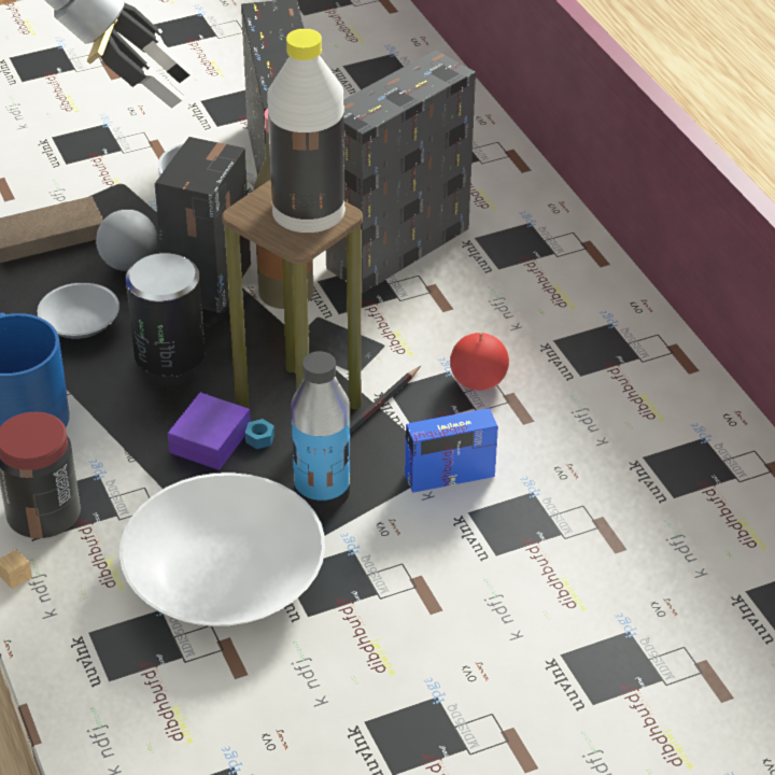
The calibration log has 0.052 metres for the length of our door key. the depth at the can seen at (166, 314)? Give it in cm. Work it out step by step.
Actual size ≈ 12.5 cm
Opposite edges: (160, 254), (170, 375)
Size in the image = √((170 − 160)² + (375 − 254)²) = 121 px
Focal length ≈ 1930 px
Distance = focal length × actual size / size in the image = 1930 × 12.5 / 121 = 199.4 cm
